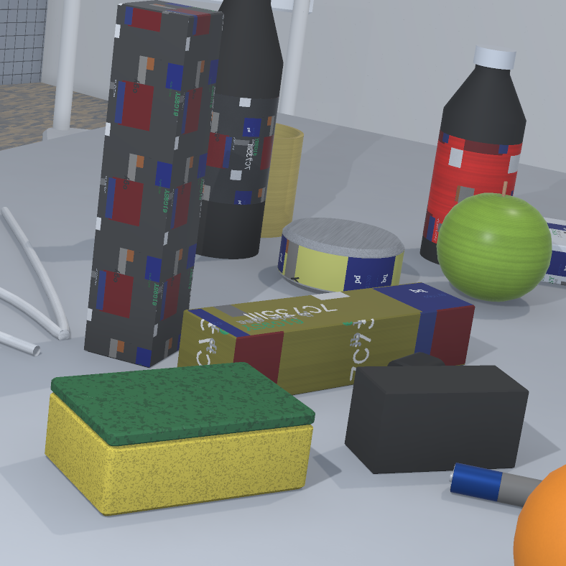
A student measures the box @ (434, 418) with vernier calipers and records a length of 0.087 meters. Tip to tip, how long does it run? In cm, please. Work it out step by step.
True span ≈ 8.7 cm (given)
There's nothing to calculate: the length is 8.7 cm.
